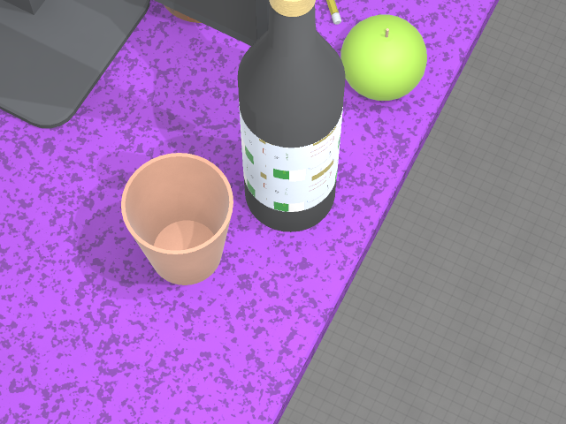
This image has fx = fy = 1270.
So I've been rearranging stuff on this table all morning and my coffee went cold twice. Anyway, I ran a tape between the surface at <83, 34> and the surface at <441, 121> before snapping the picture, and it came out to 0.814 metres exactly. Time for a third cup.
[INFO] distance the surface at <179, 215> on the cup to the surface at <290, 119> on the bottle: 0.145 metres
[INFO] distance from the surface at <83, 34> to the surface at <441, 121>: 0.814 metres
